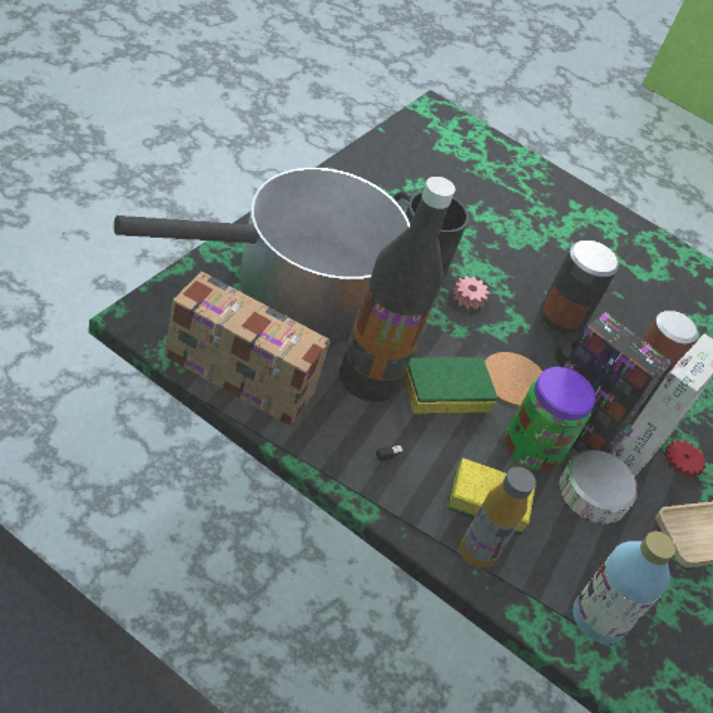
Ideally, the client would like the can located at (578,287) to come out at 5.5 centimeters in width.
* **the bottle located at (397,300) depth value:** 113.2 centimeters
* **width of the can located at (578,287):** 6.2 centimeters
